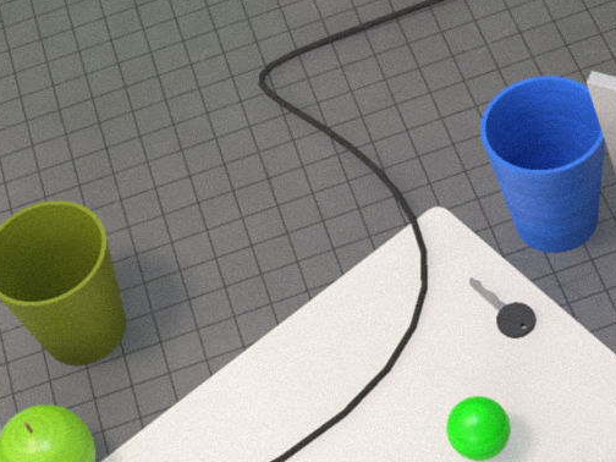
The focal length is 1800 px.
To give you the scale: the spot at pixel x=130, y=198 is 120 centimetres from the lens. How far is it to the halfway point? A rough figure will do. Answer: 60 centimetres.
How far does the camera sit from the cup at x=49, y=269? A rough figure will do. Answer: Roughly 113 centimetres.
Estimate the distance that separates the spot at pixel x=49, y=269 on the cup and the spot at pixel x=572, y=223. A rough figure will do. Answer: Roughly 33 centimetres.
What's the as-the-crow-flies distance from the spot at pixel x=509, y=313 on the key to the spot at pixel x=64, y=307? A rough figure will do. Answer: Roughly 27 centimetres.
